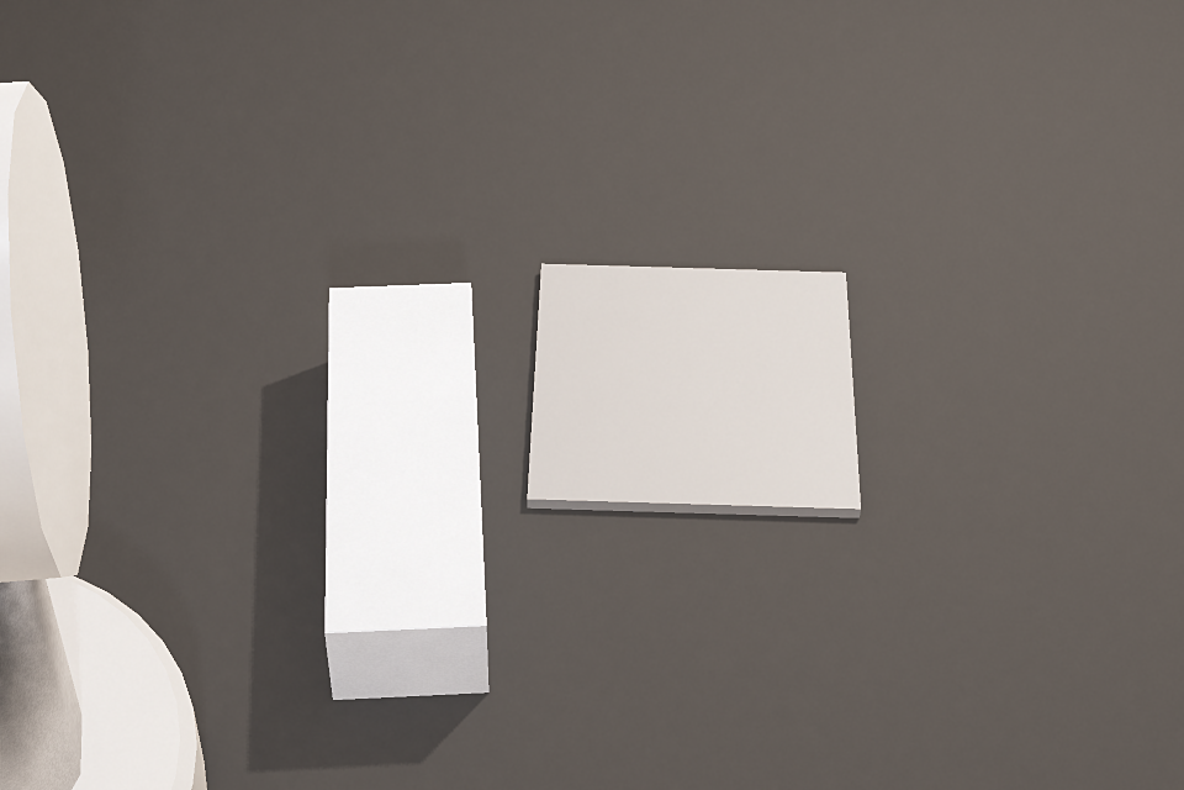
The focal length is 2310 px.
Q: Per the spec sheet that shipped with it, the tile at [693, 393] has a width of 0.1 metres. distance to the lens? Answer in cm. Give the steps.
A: True size: about 10.0 cm, as given
Opposite edges: (534, 386), (852, 395)
Apparent size = sqrt((852 - 534)^2 + (395 - 386)^2) = 318 px
Distance = focal length * true size / apparent size = 2310 * 10.0 / 318 = 72.6 cm
